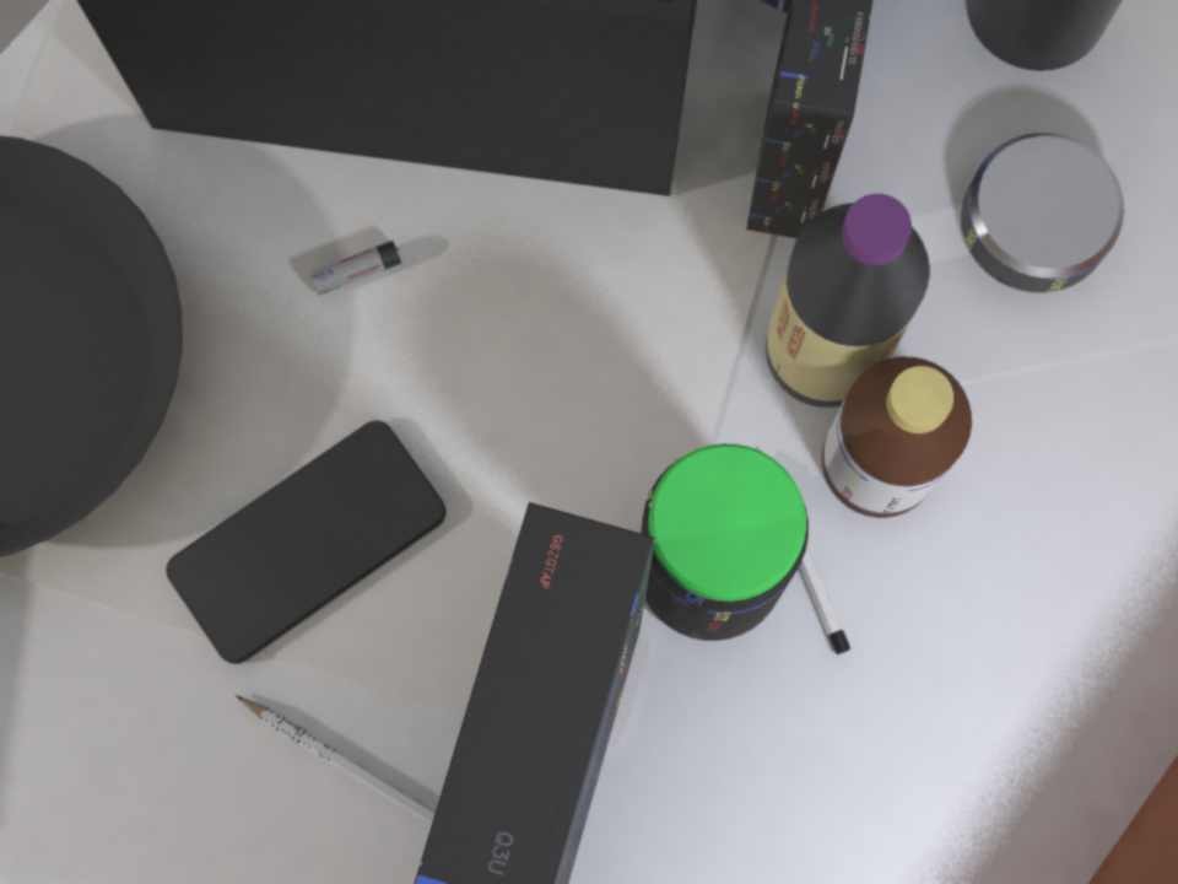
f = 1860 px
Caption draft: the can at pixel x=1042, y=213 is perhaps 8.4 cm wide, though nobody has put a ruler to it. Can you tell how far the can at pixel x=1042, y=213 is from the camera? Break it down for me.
True span ~ 8.4 cm
Edge pixels: (974, 174), (1109, 251)
Span in pixels = sqrt((1109 - 974)**2 + (251 - 174)**2) = 155 px
Distance from the camera = focal length * true span / span in pixels = 1860 * 8.4 / 155 = 100.8 cm
